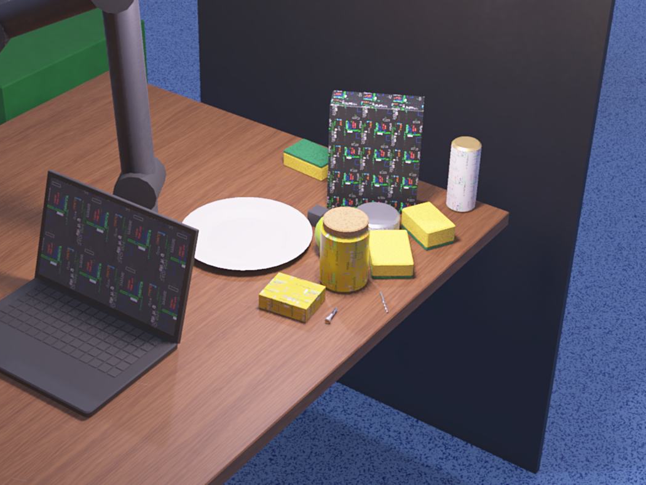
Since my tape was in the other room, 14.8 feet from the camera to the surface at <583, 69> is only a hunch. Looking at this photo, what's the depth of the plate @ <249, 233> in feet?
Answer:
7.3
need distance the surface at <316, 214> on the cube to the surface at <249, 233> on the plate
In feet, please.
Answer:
0.4
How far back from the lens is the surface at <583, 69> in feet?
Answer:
8.1
